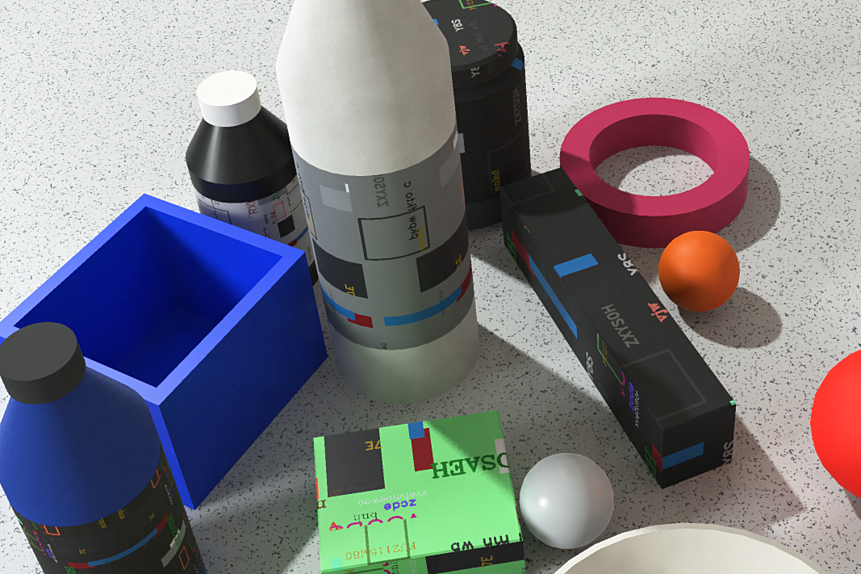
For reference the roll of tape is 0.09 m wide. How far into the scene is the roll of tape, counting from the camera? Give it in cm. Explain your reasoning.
Physical size ~ 9.0 cm, as given
Opposite edges: (566, 173), (748, 173)
Apparent size = 748 - 566 = 182 px
Focal length ~ 1380 px
Depth = focal length * physical size / apparent size = 1380 * 9.0 / 182 = 68.2 cm
